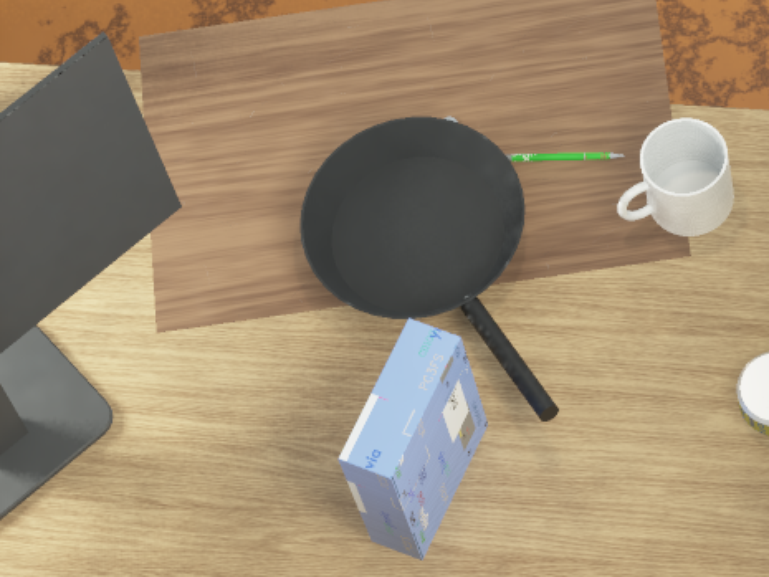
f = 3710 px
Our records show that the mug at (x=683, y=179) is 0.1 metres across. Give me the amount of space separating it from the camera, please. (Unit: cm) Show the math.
Real span = 10.0 cm (given)
Edges: (640, 163), (734, 190)
Span in the image = sqrt((734 - 640)**2 + (190 - 163)**2) = 98 px
Depth = focal length * real span / span in the image = 3710 * 10.0 / 98 = 378.6 cm
